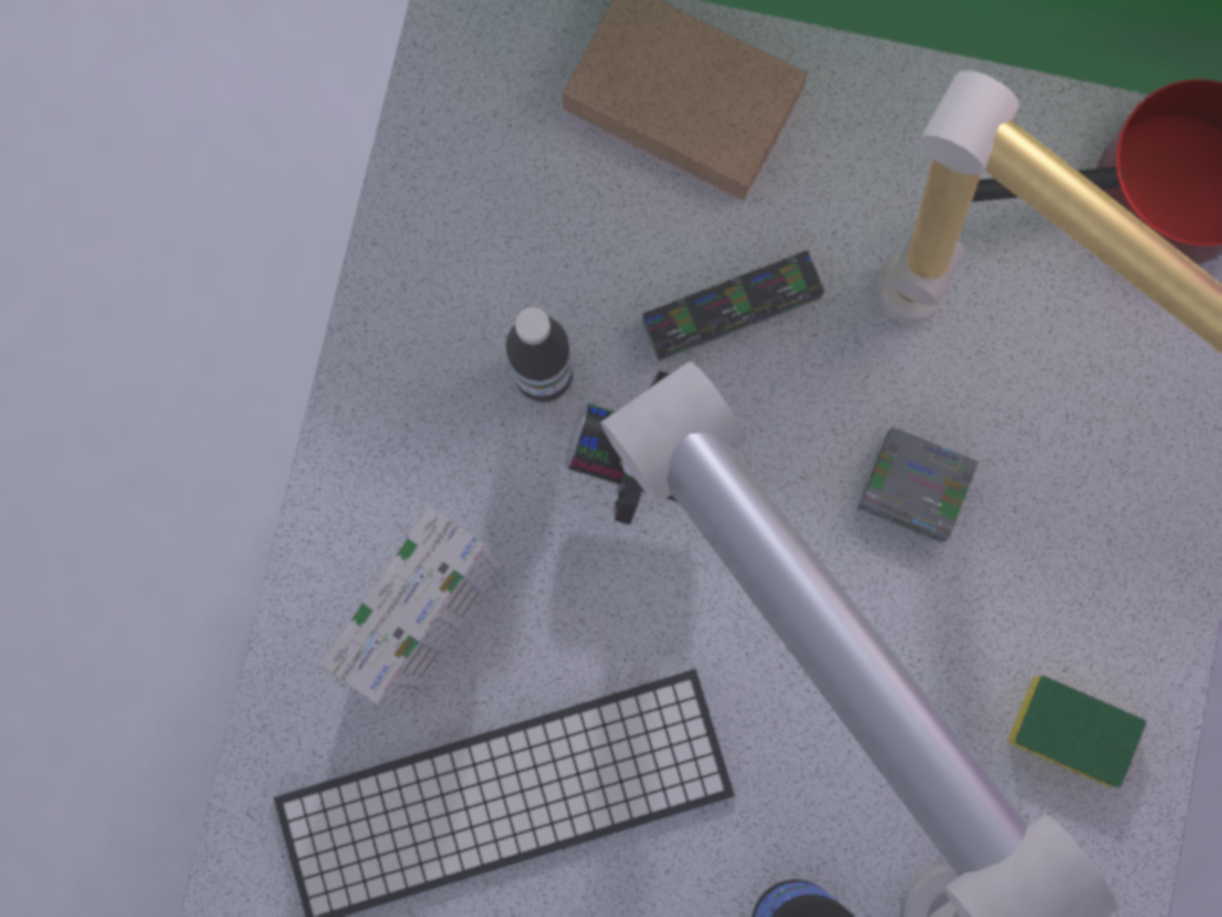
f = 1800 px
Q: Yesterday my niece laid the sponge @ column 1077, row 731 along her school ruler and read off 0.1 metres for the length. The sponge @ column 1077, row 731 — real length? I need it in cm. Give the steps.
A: True span: about 10.0 cm, as given
So the length is 10.0 cm.
